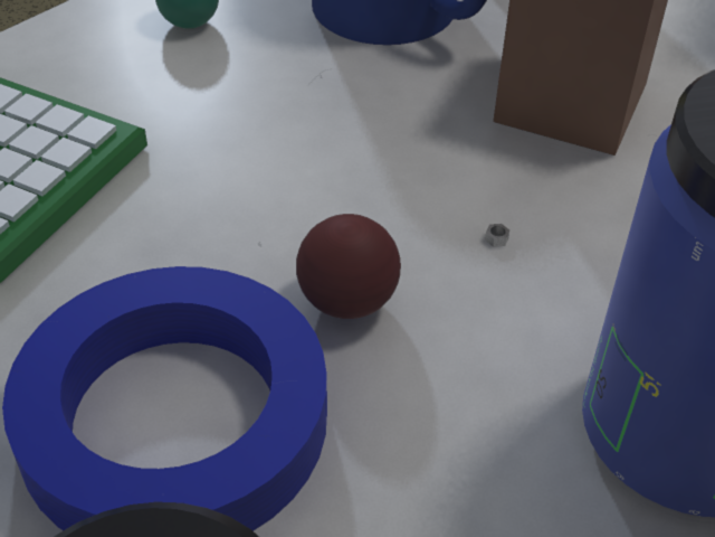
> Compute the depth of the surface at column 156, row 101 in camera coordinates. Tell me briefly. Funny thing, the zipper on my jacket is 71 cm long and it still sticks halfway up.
52.9 cm, roughly.
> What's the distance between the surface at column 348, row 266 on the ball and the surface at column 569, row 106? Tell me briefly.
Just about 16.5 cm.
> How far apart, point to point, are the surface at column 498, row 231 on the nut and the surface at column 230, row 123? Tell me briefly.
About 15.1 cm.
